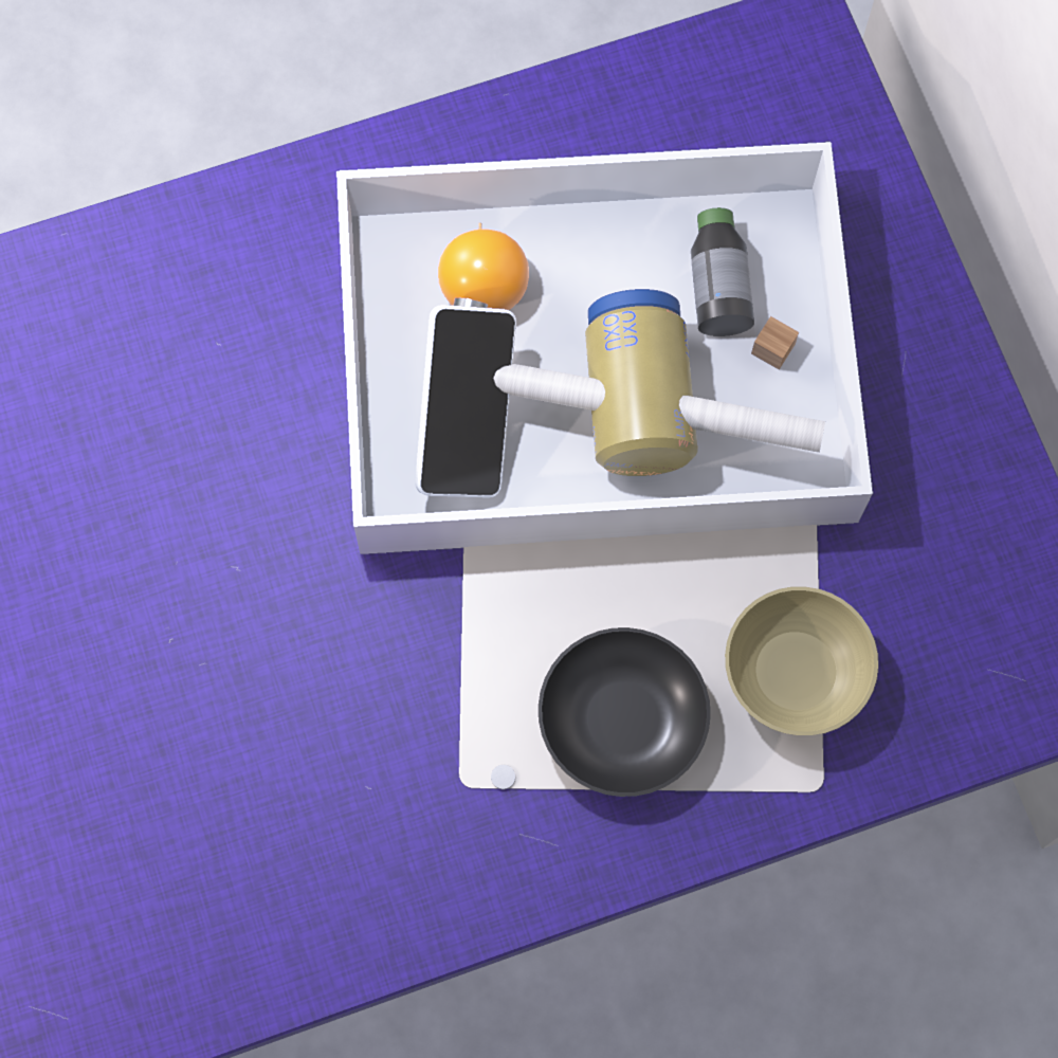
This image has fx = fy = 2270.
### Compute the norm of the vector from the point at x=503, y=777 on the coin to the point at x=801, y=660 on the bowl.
0.25m

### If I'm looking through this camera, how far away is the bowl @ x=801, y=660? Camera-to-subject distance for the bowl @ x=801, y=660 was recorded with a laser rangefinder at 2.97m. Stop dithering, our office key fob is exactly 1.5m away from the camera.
2.97m

